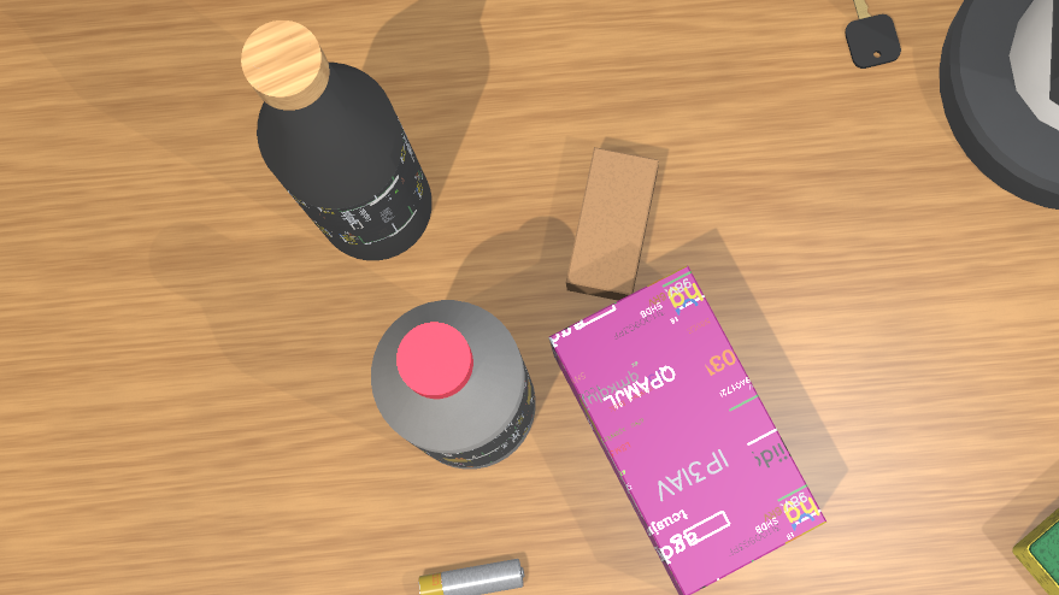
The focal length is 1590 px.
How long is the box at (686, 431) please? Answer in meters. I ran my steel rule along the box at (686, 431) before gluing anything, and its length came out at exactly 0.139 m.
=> 0.139
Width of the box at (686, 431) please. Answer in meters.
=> 0.078
